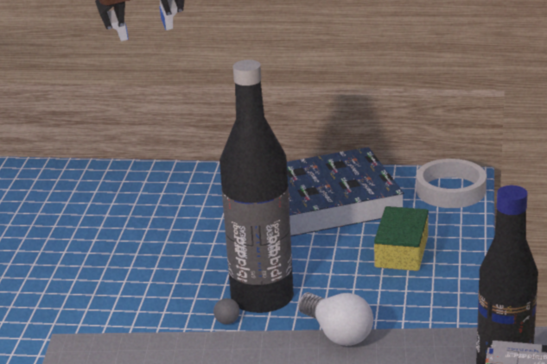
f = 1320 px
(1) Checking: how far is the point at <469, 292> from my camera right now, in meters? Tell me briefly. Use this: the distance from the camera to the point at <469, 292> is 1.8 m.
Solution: The answer is 1.8 m.
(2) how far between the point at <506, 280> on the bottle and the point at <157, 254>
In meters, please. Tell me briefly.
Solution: It comes to 0.6 m.
